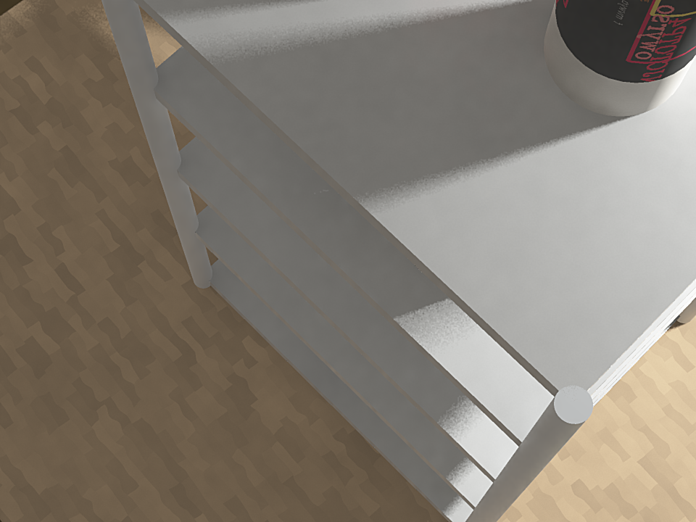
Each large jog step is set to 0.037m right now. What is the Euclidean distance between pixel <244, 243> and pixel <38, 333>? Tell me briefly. Looks like 0.249m.
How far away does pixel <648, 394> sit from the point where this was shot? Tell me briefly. Somewhere near 1.224m.
